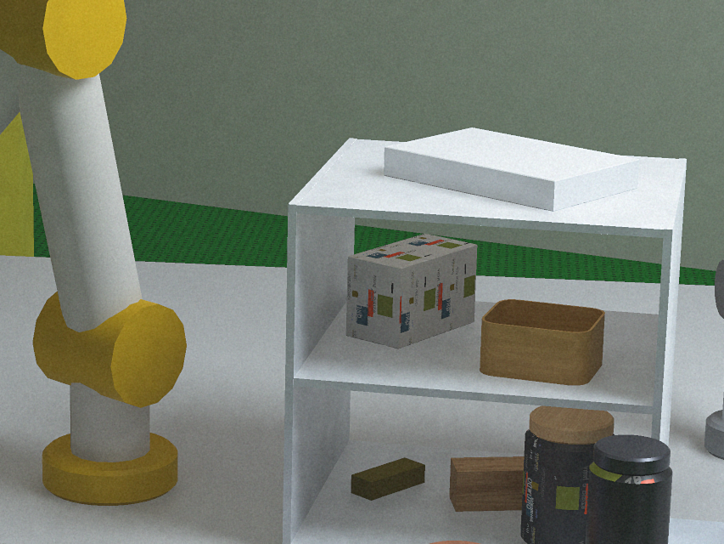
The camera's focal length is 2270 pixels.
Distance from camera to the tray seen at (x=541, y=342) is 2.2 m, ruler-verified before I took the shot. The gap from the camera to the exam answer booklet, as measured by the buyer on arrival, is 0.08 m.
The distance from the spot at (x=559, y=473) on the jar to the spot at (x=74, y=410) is 0.5 m.
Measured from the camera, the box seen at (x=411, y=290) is 2.3 m away.
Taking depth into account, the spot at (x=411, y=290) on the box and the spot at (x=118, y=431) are 0.3 m apart.
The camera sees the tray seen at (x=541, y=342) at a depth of 2.2 m.
